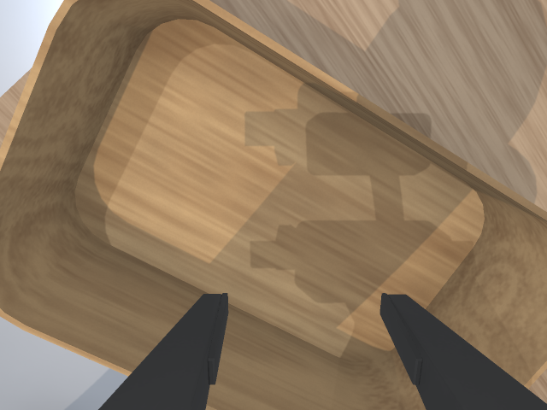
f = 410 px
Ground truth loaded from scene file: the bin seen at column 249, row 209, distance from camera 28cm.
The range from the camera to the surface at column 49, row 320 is 20cm.
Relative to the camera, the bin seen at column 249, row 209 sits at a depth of 28cm.
